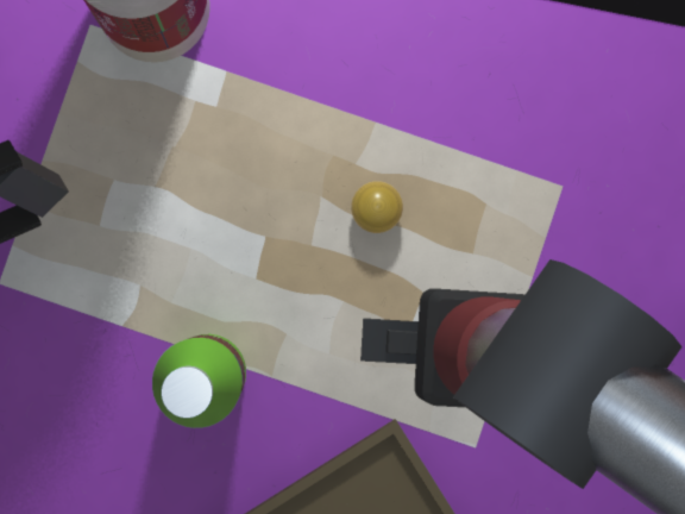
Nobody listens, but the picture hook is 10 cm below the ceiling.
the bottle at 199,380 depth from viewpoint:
77.1 cm
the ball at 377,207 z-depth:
97.2 cm
